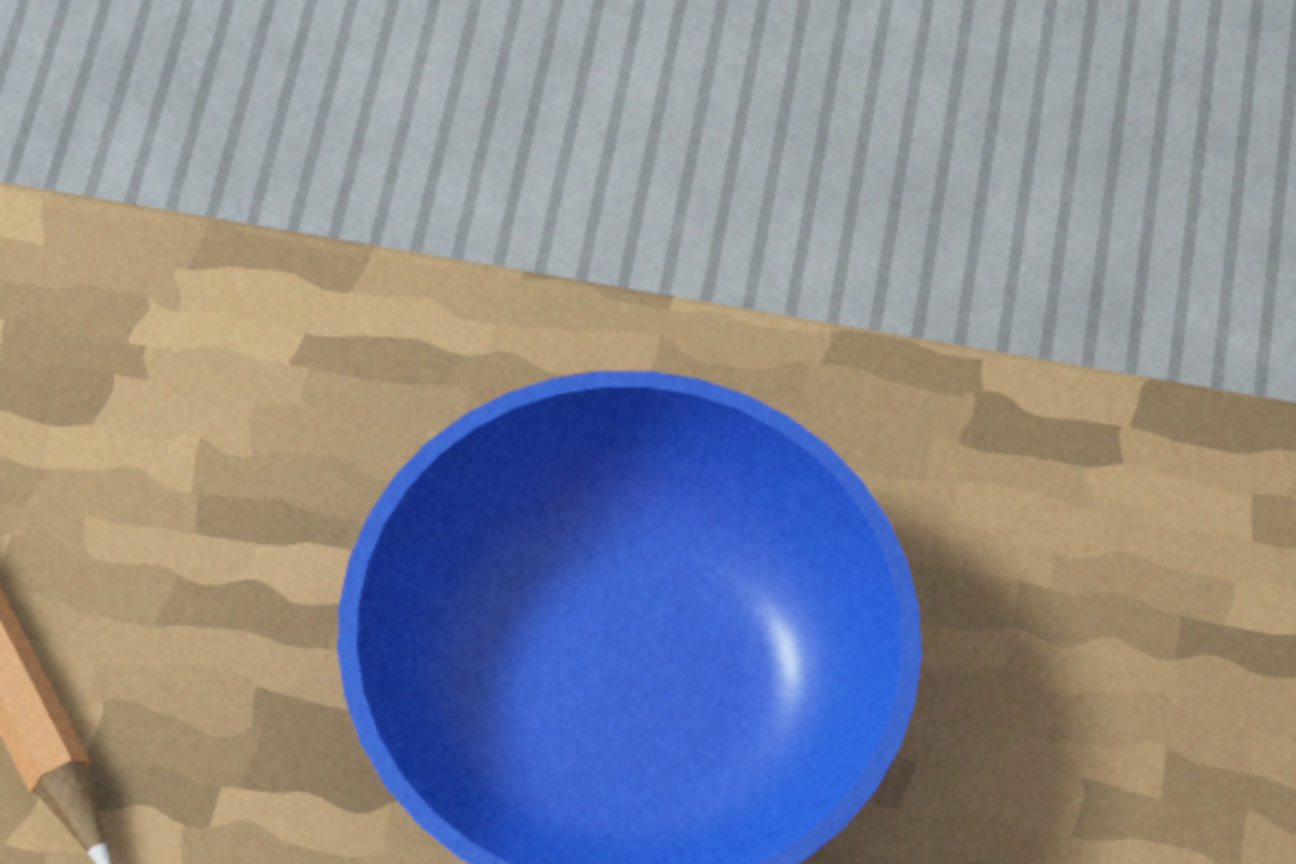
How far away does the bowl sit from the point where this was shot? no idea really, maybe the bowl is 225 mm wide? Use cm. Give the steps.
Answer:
Physical size ≈ 8.8 cm
Opposite edges: (430, 441), (827, 839)
Apparent size = √((827 - 430)² + (839 - 441)²) = 562 px
Focal length ≈ 3030 px
Depth = focal length × physical size / apparent size = 3030 × 8.8 / 562 = 47.4 cm
